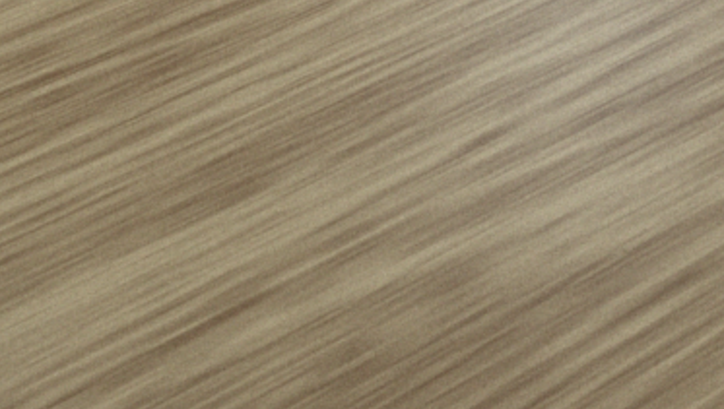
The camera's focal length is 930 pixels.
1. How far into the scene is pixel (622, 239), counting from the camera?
The depth is 0.161 metres.
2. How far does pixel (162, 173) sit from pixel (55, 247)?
My estimate is 0.024 metres.
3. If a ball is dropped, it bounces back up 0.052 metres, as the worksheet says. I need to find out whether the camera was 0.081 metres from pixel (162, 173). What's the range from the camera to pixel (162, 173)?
0.182 metres from the camera.
